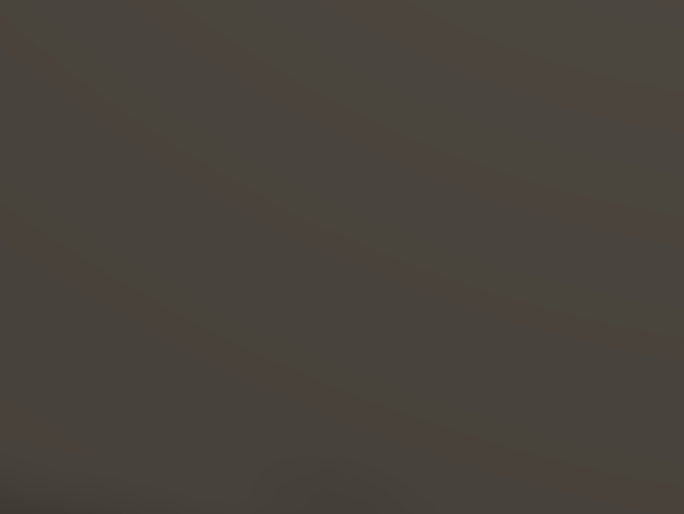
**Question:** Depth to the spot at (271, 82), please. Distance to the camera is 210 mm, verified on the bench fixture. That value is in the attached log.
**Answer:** 210 mm.

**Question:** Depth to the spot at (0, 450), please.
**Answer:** 300 mm.

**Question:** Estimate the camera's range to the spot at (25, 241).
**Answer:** 252 mm.

